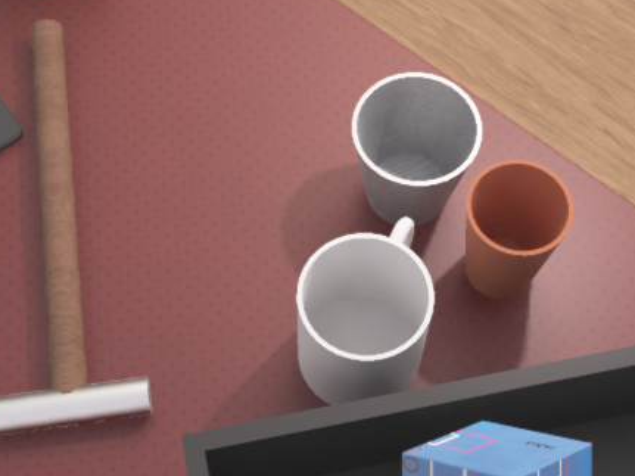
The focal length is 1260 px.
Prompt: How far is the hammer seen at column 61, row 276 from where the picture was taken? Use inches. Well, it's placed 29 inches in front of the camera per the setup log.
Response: 29 inches.

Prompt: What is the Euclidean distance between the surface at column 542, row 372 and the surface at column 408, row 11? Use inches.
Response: 41.3 inches.

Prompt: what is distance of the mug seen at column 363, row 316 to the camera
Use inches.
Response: 29.4 inches.

